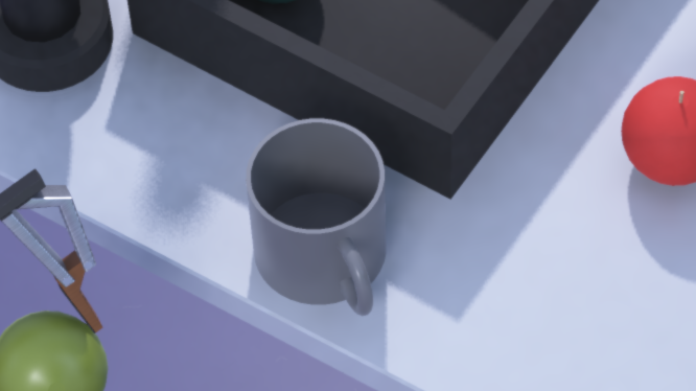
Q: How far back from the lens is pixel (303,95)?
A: 165 centimetres from the camera.
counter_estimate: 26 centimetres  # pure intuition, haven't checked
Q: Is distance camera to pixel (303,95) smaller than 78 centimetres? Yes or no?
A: No.
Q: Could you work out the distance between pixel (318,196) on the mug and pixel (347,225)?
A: I get 11 centimetres.
